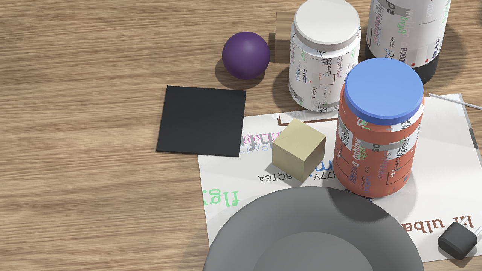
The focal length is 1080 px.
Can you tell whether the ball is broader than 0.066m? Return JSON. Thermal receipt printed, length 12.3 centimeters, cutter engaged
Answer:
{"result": false}
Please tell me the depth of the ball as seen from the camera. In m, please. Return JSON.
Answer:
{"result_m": 1.246}
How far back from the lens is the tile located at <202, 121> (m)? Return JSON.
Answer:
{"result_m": 1.248}
